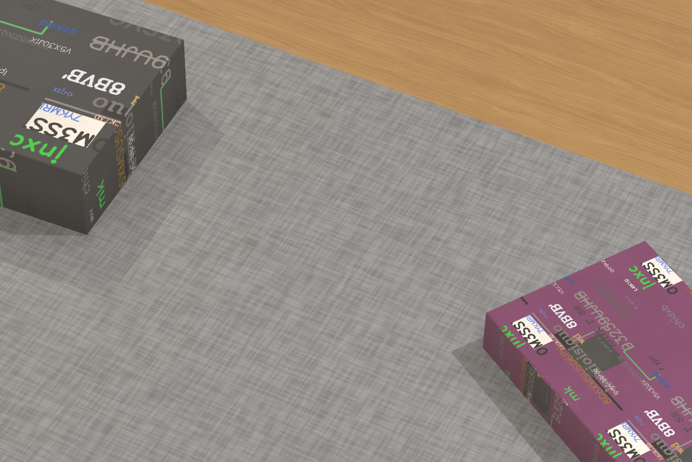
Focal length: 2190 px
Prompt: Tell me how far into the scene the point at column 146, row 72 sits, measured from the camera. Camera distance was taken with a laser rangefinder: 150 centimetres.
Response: 150 centimetres.

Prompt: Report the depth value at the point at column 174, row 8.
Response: 284 centimetres.

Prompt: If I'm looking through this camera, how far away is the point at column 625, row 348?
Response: 136 centimetres.

